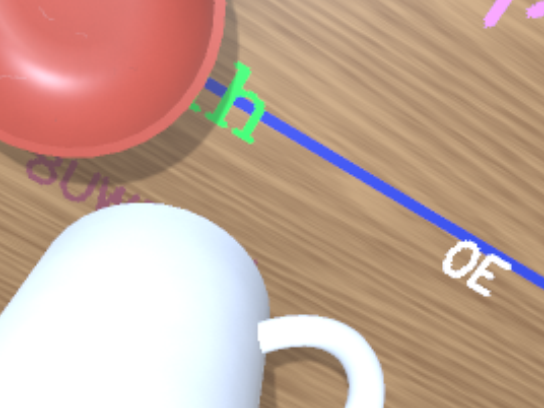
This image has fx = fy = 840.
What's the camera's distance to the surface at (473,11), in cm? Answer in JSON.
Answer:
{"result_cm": 24.6}
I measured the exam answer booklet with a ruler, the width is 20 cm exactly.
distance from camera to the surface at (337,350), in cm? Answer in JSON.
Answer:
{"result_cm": 24.2}
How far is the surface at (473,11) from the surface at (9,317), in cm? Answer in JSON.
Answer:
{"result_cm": 15.6}
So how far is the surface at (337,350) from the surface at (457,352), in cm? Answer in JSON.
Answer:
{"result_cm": 6.7}
